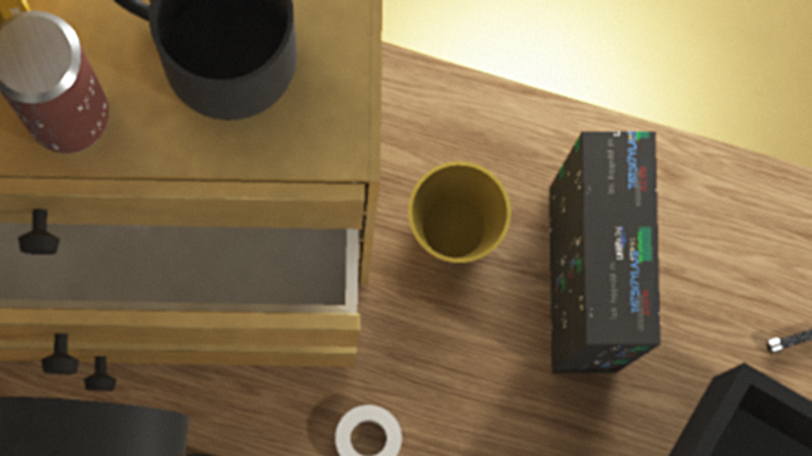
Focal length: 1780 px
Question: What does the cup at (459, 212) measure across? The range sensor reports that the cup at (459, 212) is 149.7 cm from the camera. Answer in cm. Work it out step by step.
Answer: Distance ≈ 149.7 cm (your figure)
Edges: (408, 211), (510, 211)
Size in the image = 510 − 408 = 102 px
Physical size = distance × size in the image / focal length = 149.7 × 102 / 1780 = 8.6 cm
